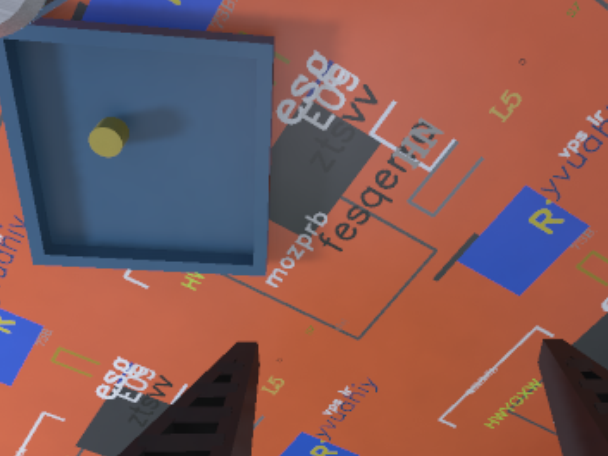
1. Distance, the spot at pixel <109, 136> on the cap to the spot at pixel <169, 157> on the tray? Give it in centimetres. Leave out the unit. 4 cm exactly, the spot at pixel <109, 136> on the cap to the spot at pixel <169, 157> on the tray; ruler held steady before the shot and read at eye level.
4
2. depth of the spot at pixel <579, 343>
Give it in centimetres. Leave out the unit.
48.2
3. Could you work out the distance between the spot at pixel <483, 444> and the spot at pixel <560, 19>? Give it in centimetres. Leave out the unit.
37.4
